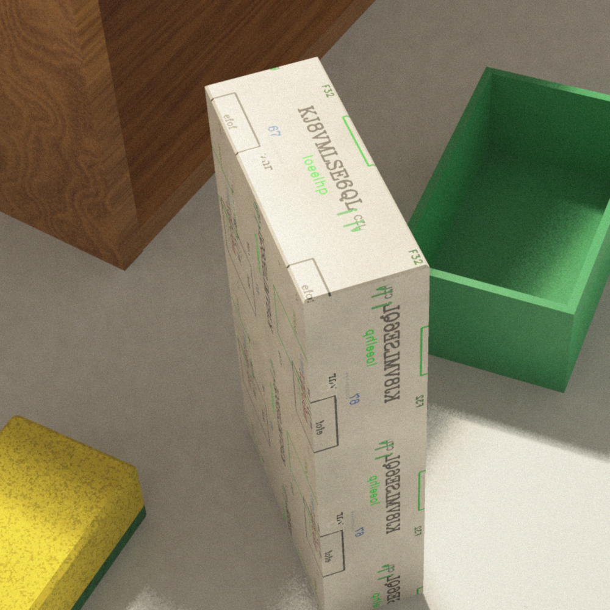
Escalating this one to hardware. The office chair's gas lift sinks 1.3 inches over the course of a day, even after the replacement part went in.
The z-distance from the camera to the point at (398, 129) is 29.2 inches.
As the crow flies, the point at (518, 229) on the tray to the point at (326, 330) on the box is 10.2 inches.
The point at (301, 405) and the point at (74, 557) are 4.8 inches apart.
